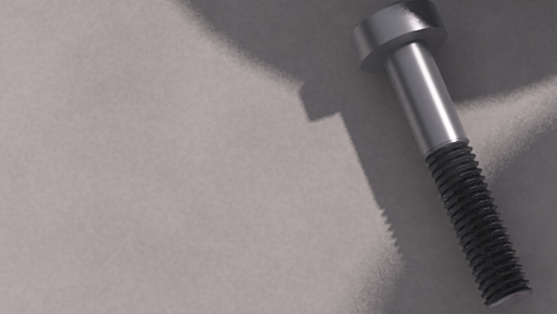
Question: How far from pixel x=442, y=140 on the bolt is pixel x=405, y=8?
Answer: ~2.2 centimeters

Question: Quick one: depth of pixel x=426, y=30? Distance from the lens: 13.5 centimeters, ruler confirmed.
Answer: 13.5 centimeters

